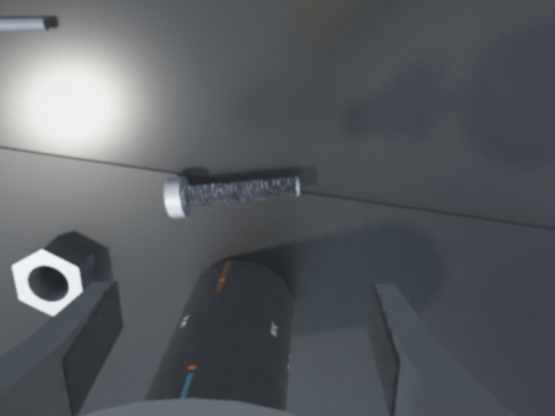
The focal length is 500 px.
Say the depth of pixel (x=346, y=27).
~21cm.
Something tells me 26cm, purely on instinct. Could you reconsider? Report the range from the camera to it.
~21cm.
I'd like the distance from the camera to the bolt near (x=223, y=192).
~22cm.
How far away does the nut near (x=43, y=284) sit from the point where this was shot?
~26cm.
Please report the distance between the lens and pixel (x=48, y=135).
~24cm.
